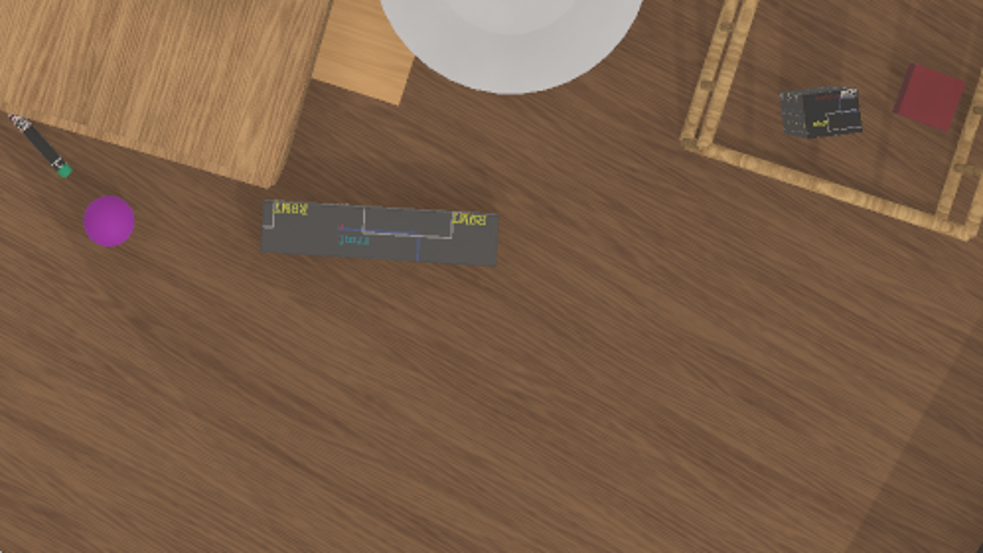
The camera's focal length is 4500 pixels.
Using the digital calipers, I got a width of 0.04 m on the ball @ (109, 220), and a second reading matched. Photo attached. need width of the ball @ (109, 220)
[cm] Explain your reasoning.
Real size ≈ 4.0 cm (given)
No estimate is needed, so the answer is 4.0 cm.
